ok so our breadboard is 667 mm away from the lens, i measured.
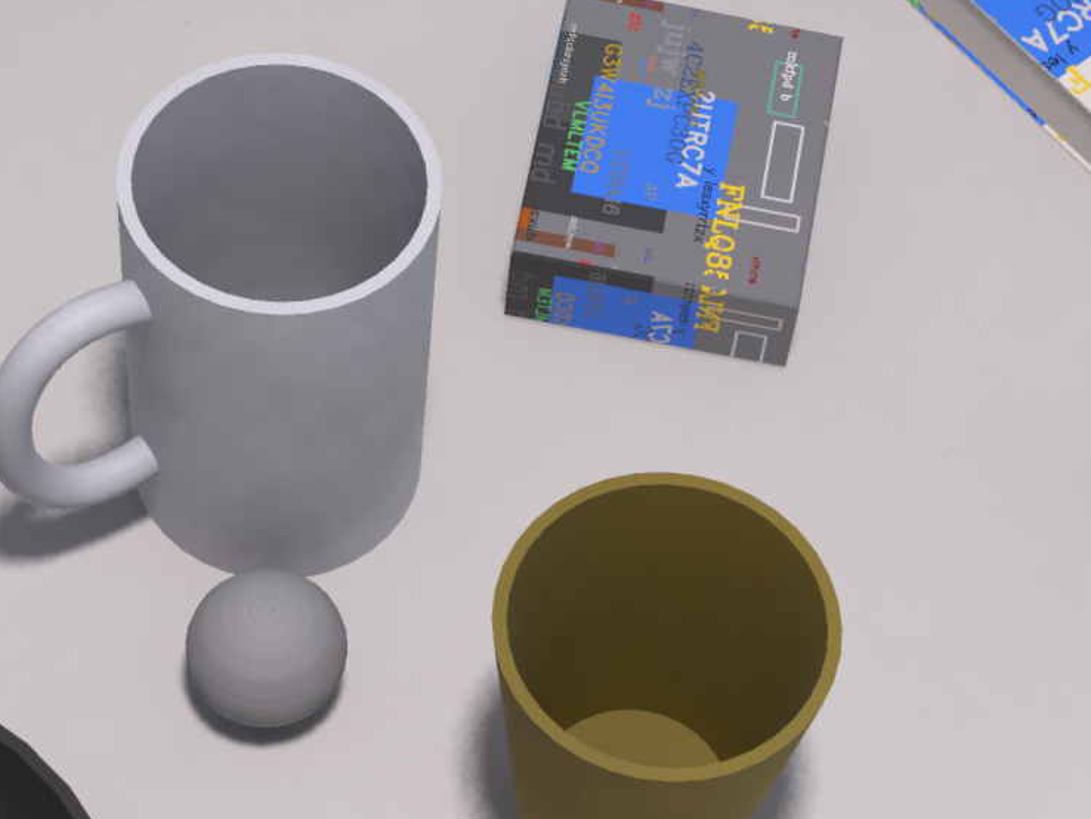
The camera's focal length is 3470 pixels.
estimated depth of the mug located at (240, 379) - 730 mm.
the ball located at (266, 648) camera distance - 756 mm.
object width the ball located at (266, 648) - 34 mm.
